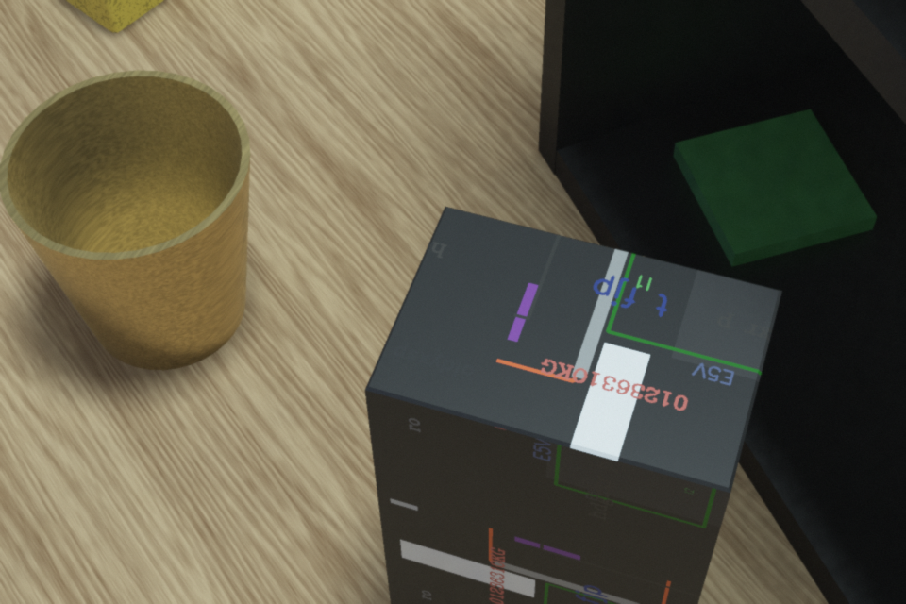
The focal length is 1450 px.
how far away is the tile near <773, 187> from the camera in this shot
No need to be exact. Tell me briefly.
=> In camera coordinates, the tile near <773, 187> has a depth of 59cm.
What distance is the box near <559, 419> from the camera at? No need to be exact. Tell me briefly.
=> The box near <559, 419> sits 35cm from the camera.
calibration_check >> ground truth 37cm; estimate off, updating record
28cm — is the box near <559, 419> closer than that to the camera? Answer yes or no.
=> no
